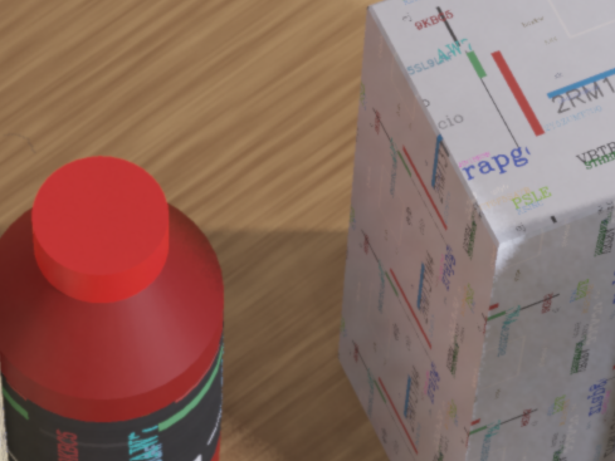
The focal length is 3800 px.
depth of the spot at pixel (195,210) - 96.9 centimetres.
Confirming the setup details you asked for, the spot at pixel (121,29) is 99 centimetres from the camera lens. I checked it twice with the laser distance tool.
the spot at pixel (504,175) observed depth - 78.2 centimetres.
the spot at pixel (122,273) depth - 82.4 centimetres.
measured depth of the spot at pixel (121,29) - 99 centimetres.
